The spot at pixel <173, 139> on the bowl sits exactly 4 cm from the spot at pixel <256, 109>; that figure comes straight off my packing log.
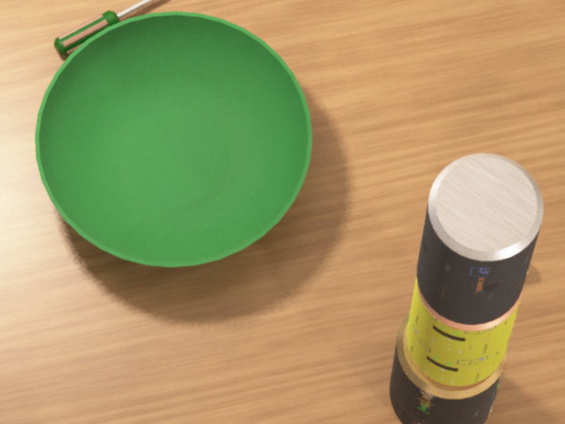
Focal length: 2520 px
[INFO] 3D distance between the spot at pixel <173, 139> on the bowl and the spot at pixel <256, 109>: 4 cm.
